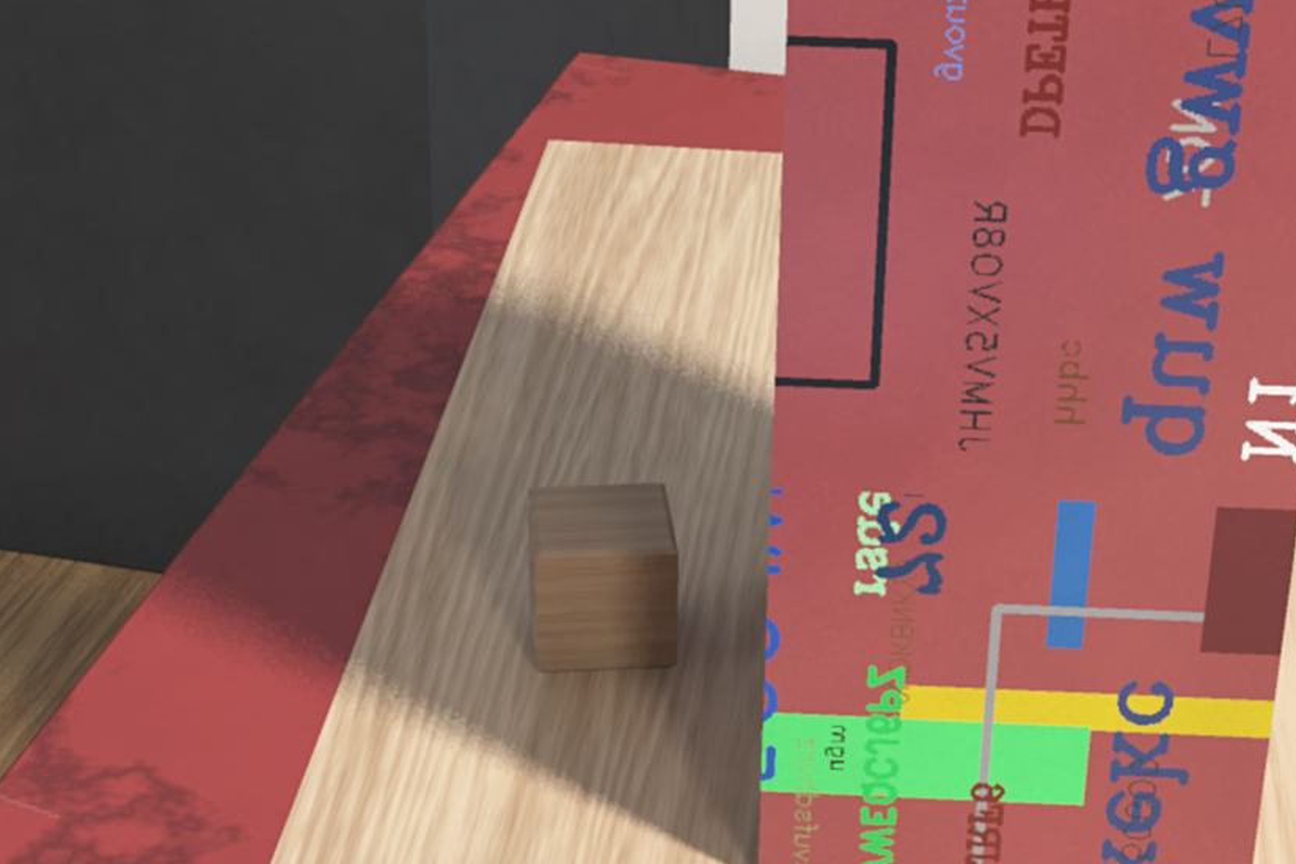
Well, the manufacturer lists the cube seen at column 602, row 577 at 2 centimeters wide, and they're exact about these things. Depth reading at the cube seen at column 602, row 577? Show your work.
Actual size ≈ 2.0 cm (your figure)
Edges: (530, 580), (678, 574)
Size in pixels = √((678 − 530)² + (580 − 574)²) = 148 px
Focal length ≈ 3020 px
Distance = focal length × actual size ÷ size in pixels = 3020 × 2.0 ÷ 148 = 40.8 cm
